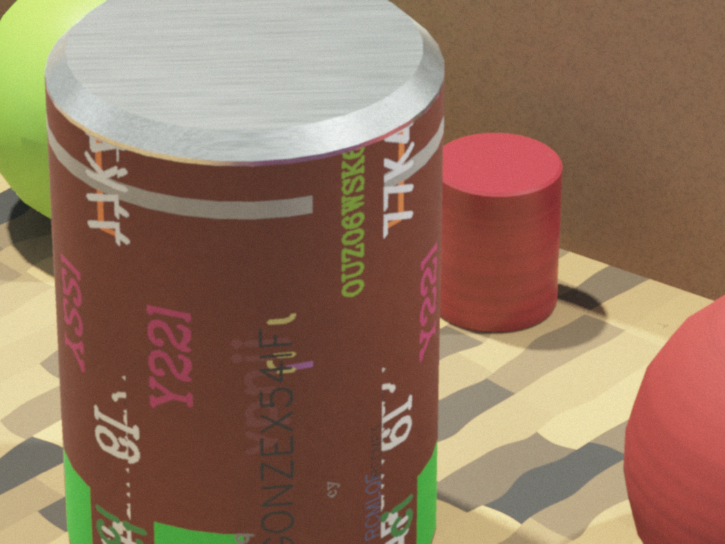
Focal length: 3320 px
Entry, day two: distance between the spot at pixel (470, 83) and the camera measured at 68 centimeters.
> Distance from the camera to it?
The depth is 68 centimeters.
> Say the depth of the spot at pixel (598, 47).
The camera is 65.7 centimeters from the spot at pixel (598, 47).
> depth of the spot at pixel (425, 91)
That's 53.7 centimeters.
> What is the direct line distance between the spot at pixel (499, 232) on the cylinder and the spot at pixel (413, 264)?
I get 9.9 centimeters.
